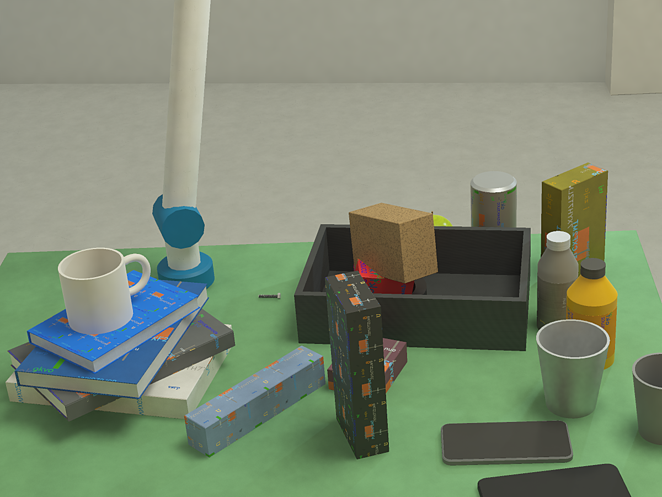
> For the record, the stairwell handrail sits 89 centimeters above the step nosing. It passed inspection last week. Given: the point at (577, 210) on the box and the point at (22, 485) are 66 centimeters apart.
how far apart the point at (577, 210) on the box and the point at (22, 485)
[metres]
It comes to 0.66 m.
